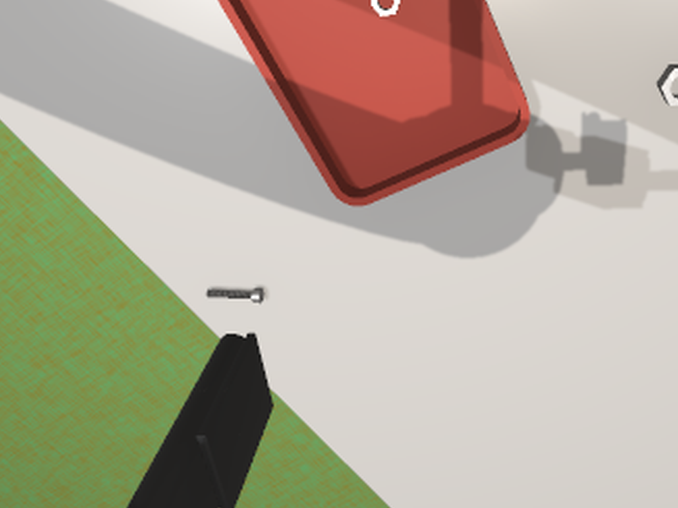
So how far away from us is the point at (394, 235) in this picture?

Maybe 38.6 centimetres.

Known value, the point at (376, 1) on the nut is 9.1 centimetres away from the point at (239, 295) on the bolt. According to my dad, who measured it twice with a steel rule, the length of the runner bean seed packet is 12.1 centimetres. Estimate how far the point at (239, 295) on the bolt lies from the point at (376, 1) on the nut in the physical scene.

I'll go with the given 9.1 centimetres.

